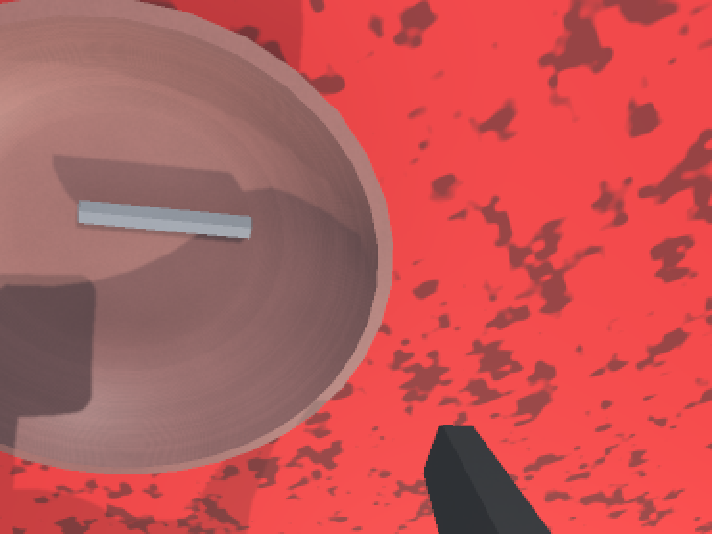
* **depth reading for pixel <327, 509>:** 23 cm
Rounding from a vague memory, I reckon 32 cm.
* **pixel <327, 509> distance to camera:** 23 cm
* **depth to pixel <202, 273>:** 16 cm
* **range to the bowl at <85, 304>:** 16 cm
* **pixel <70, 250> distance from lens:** 15 cm
